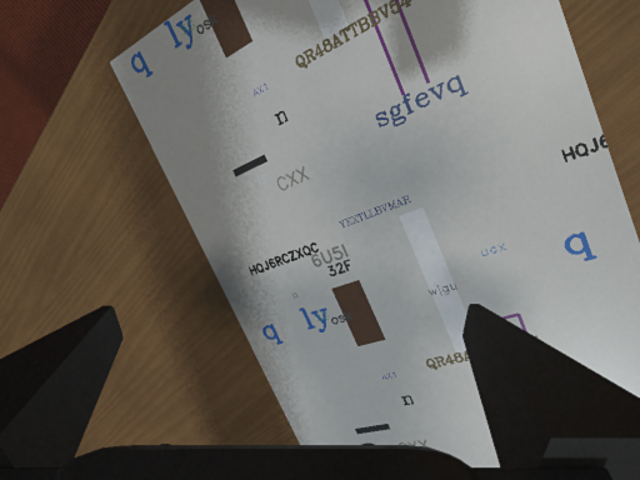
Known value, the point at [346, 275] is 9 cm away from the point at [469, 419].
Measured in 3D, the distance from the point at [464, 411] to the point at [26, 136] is 151 cm.
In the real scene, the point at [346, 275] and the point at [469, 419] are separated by 9 cm, point to point.
